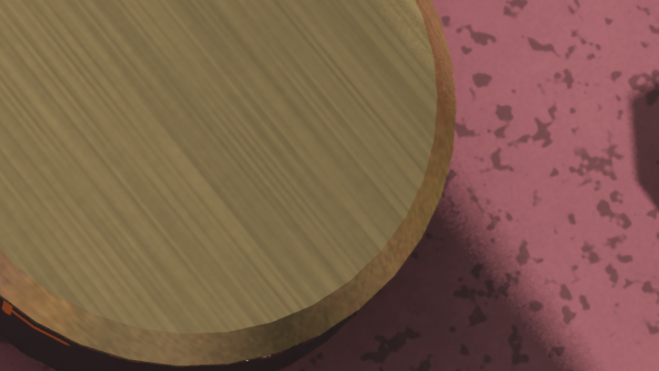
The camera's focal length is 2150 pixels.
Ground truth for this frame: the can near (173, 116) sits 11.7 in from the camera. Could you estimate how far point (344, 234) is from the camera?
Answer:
Around 11.7 in
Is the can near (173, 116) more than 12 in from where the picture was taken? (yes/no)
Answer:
No
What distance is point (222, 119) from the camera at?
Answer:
Around 11.7 in
